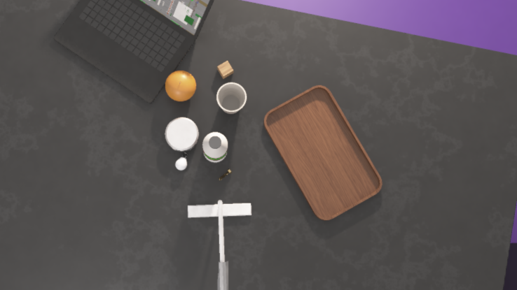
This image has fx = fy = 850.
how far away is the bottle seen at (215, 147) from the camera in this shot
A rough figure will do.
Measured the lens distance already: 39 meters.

About 2 meters, going by the photo. Is 39 meters a typo?

